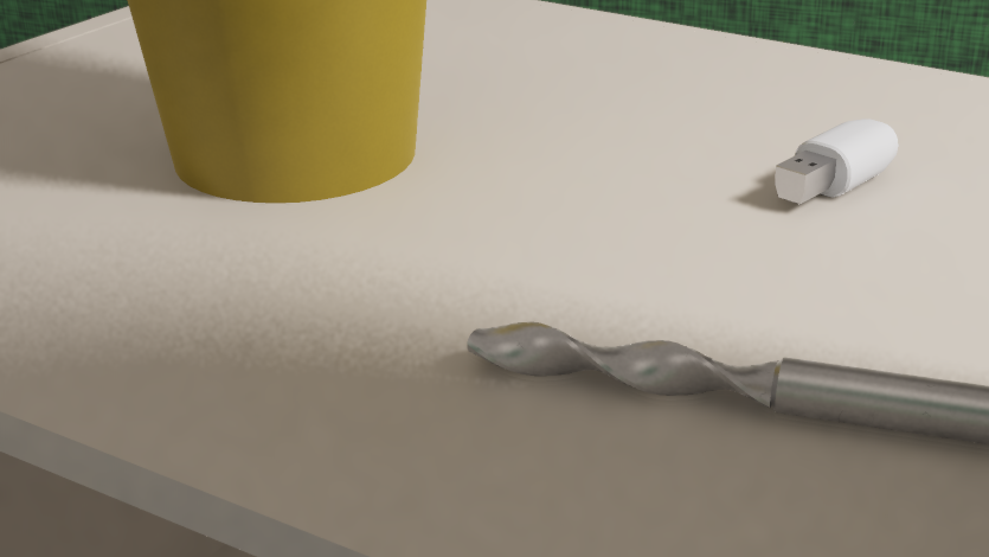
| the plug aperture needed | 1.4 centimetres |
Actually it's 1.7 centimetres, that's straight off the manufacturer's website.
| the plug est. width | 1.7 centimetres |
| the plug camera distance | 39.7 centimetres |
